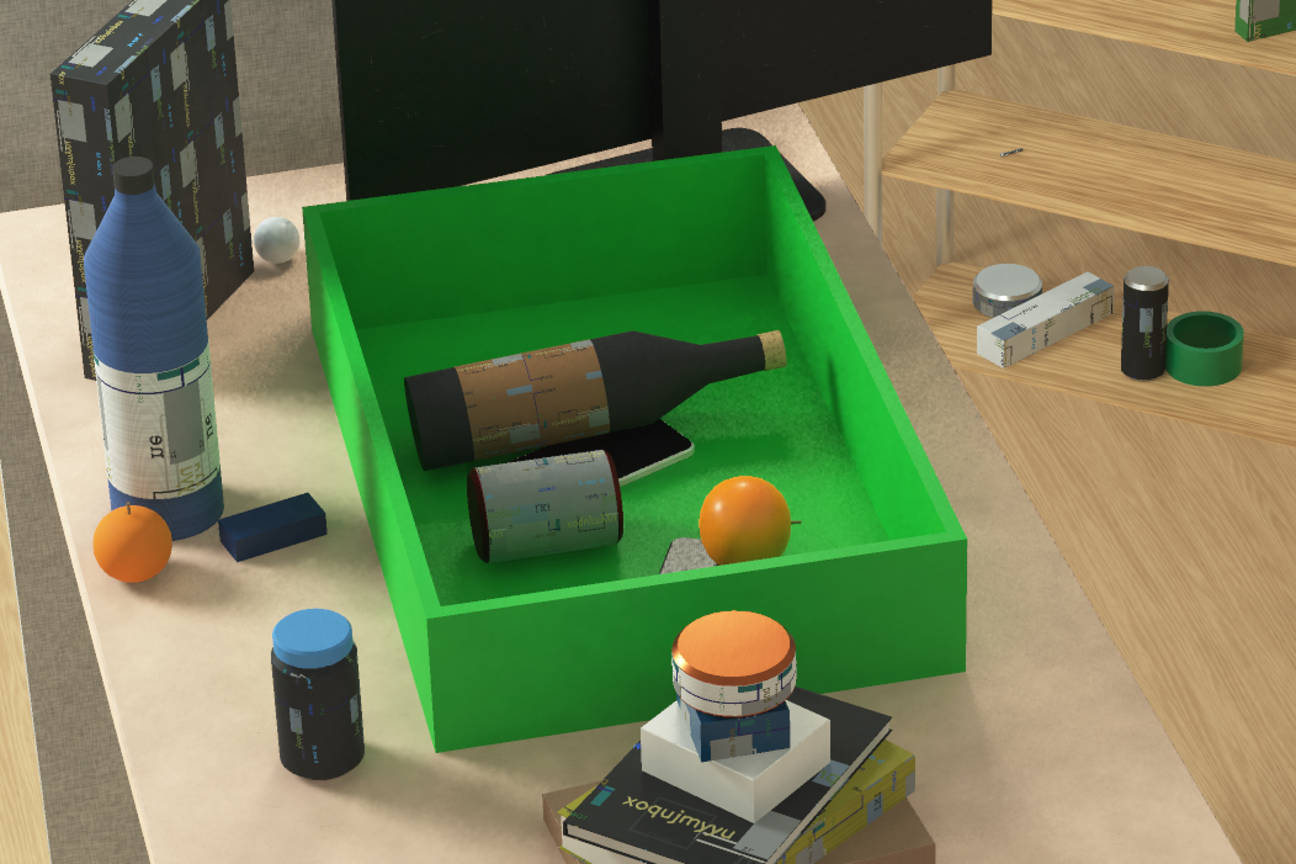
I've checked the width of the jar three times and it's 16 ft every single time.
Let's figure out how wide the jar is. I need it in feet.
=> That 16 ft doesn't fit this picture. I'd estimate 0.2 ft.
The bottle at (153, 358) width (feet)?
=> 0.3 ft.
